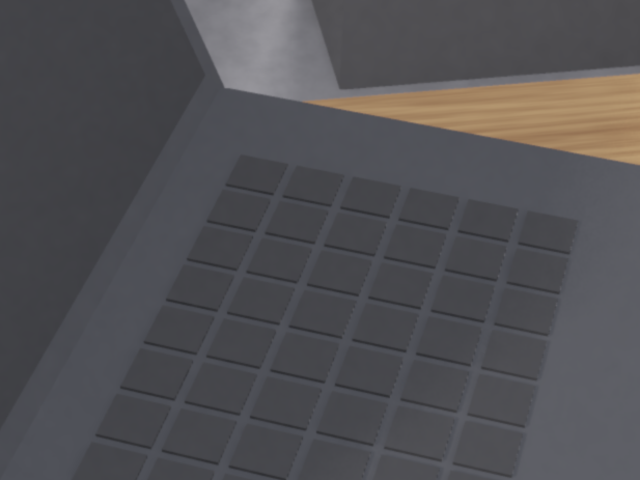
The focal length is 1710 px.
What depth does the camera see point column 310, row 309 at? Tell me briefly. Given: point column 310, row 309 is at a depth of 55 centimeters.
It's 55 centimeters.
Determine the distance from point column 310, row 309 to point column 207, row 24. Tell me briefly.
It comes to 193.6 centimeters.
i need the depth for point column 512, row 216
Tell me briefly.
That's 58.9 centimeters.
